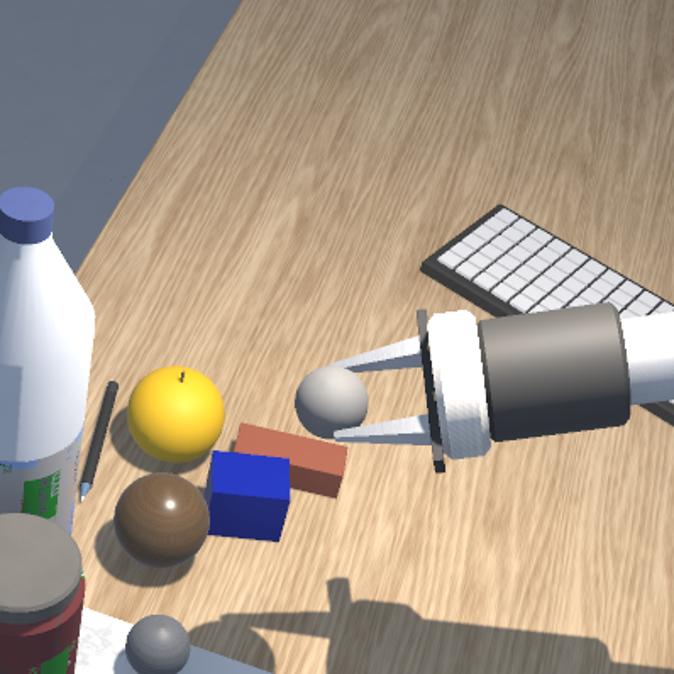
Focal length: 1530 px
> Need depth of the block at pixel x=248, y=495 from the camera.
approx. 107.1 cm
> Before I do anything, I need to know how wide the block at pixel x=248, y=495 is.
approx. 6 cm
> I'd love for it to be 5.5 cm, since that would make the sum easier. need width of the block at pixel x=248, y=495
approx. 6 cm
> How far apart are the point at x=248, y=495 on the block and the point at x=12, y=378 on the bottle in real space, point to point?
approx. 25.8 cm
